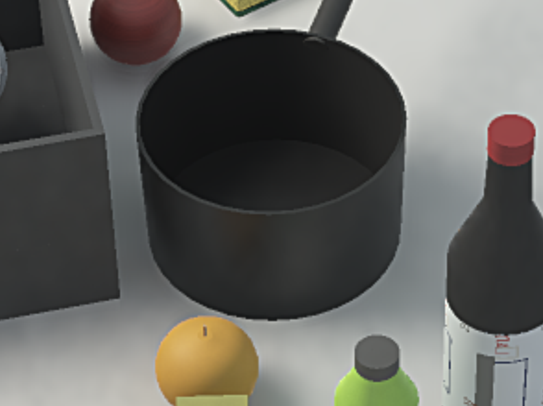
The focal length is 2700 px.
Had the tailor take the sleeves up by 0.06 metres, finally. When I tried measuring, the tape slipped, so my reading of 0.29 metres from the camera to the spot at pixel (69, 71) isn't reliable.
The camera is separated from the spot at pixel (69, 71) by 2.02 metres.
